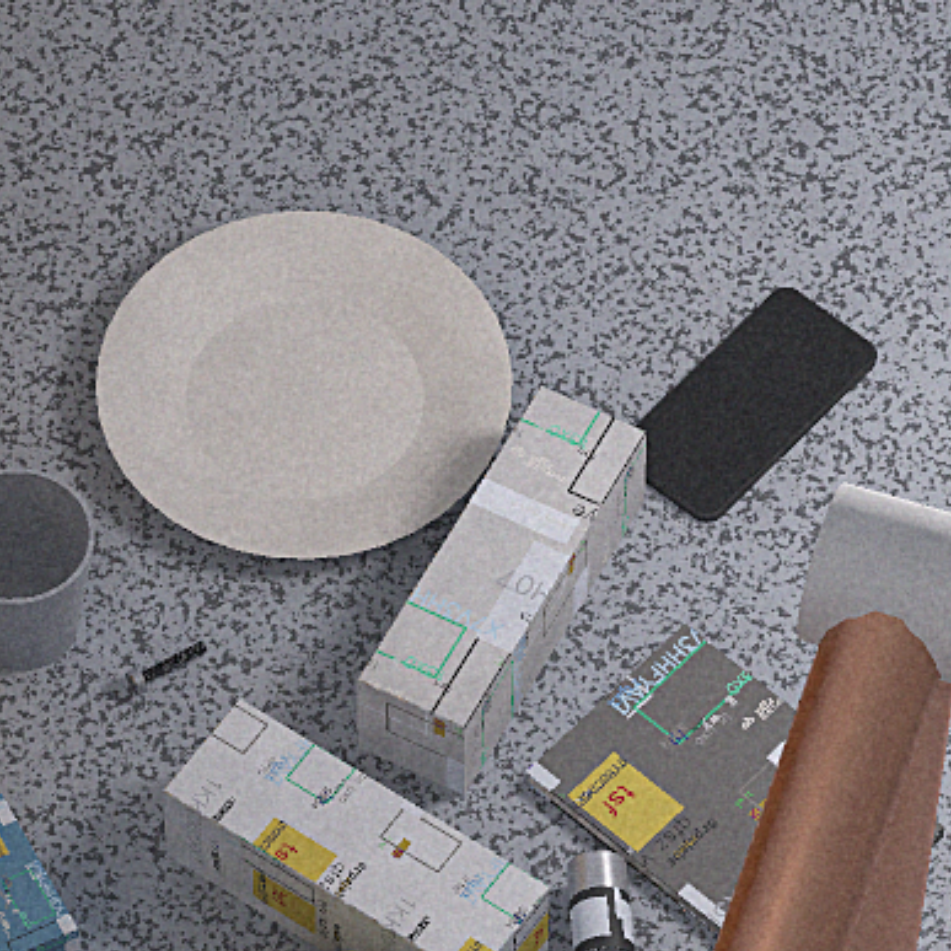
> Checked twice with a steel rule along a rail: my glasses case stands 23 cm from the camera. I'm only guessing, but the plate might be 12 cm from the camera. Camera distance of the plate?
Approximately 440 cm
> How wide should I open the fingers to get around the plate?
Approximately 23 cm
